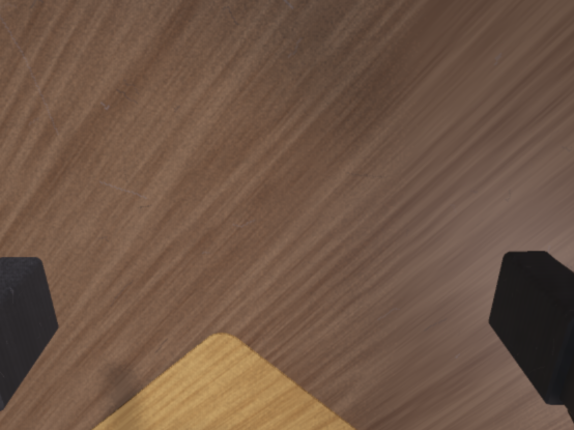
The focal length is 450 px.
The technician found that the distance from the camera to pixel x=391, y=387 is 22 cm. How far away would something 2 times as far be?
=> 44 cm
